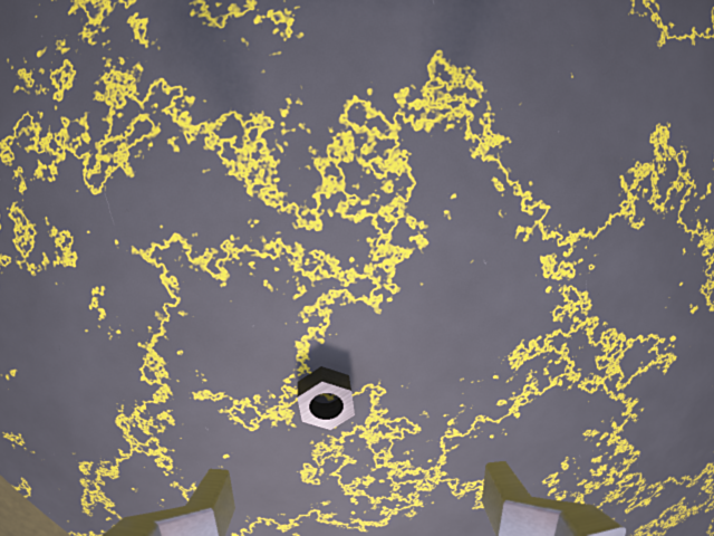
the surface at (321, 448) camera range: 0.302 metres
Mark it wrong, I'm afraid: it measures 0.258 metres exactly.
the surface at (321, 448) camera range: 0.258 metres
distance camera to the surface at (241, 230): 0.208 metres
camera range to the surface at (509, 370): 0.251 metres
